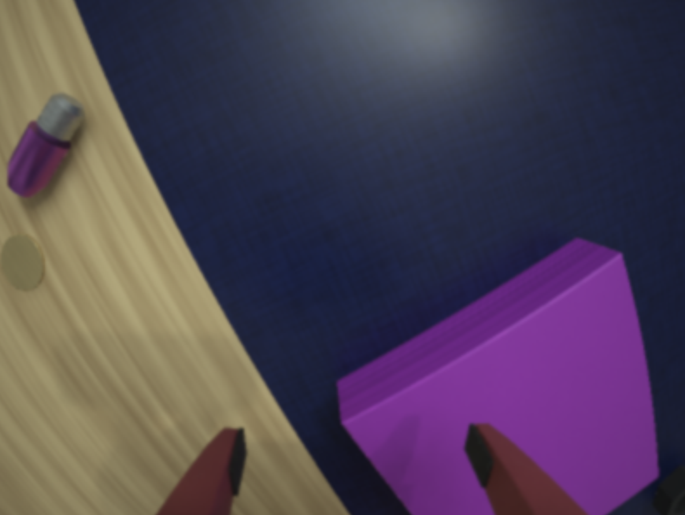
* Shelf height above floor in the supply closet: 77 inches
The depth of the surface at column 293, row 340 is 6 inches.
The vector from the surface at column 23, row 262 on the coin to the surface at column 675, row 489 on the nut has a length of 14 inches.
